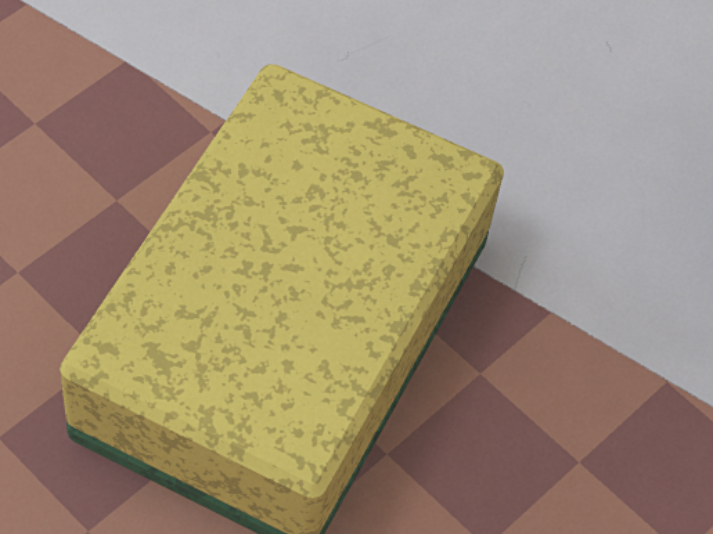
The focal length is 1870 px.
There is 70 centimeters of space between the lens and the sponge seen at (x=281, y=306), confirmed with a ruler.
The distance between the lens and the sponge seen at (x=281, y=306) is 70 centimeters.
